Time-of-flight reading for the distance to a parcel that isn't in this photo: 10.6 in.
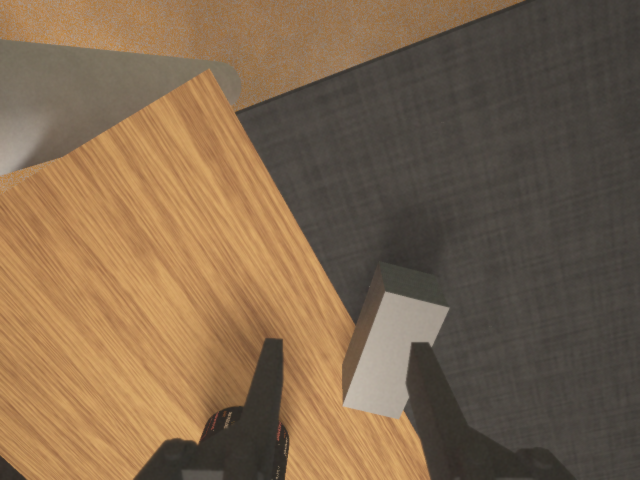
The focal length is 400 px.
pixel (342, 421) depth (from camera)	13.3 in
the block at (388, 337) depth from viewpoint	9.9 in
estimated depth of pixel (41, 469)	14.8 in
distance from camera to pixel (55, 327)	12.3 in
